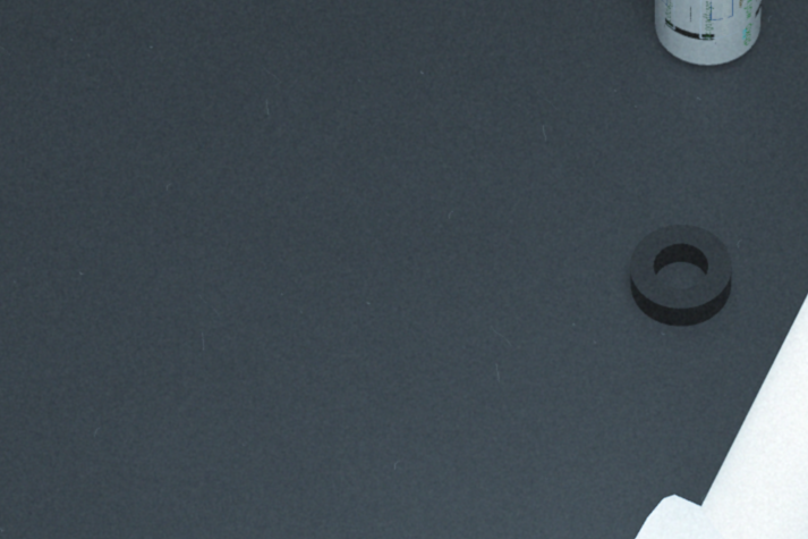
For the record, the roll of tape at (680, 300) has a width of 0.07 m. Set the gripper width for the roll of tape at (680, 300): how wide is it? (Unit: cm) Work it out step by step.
Actual size: about 7.0 cm, as given
So the width is 7.0 cm.
